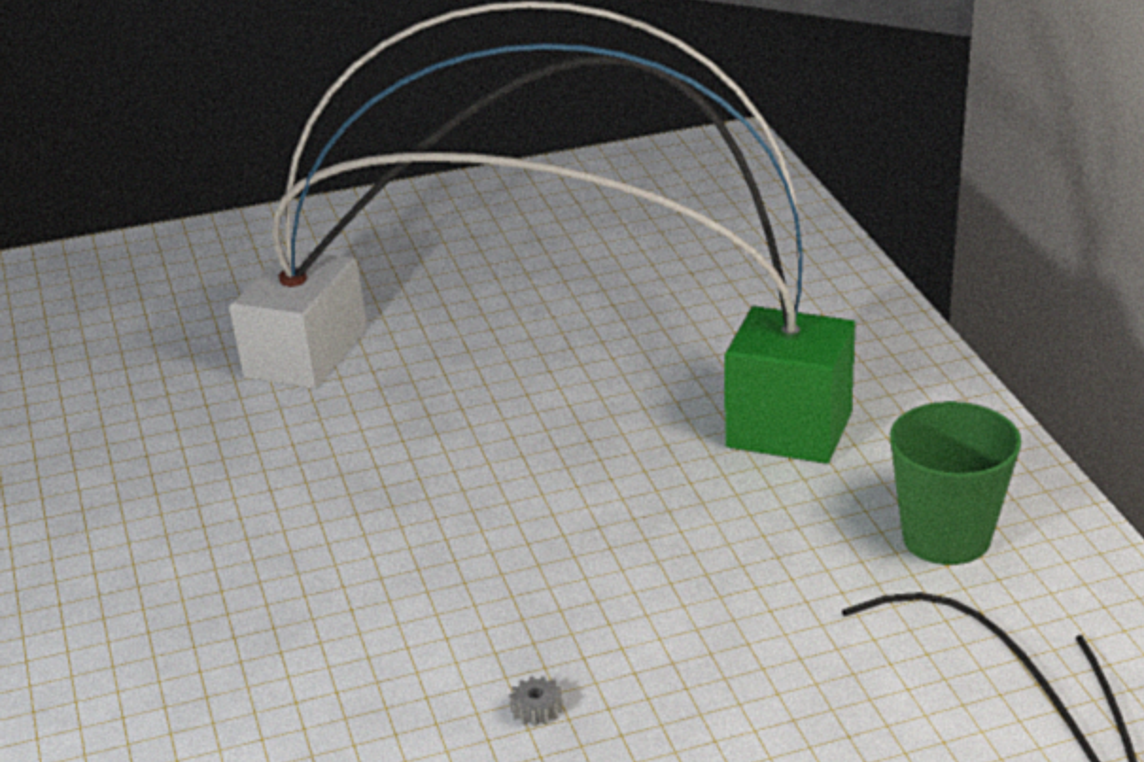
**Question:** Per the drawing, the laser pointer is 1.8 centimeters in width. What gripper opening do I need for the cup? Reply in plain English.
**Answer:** The cup has a width of 7.2 centimeters.

